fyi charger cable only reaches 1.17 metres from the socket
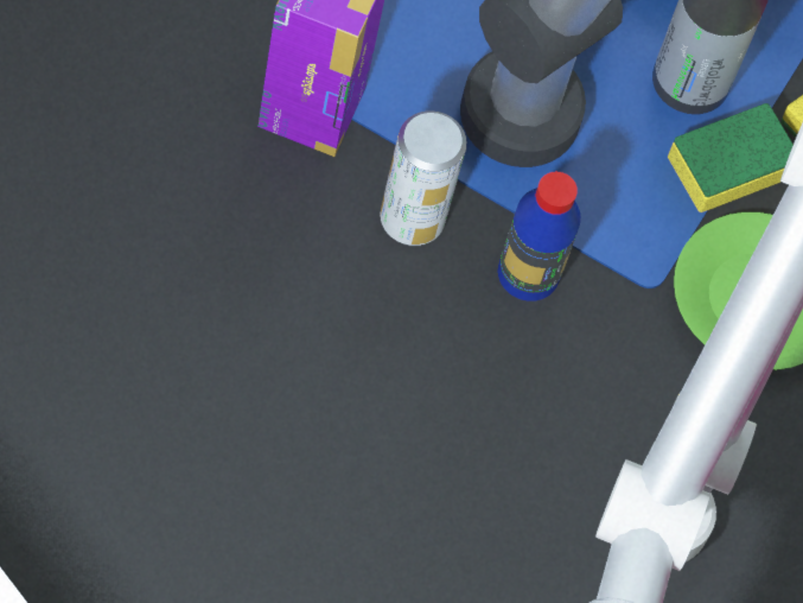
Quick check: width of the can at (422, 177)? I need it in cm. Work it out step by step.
Depth: about 228.0 cm
Endpoints: (390, 170), (455, 186)
Apparent span = sqrt((455 - 390)^2 + (186 - 170)^2) = 67 px
Focal length: about 2940 px
True span = depth * apparent span / focal length = 228.0 * 67 / 2940 = 5.2 cm
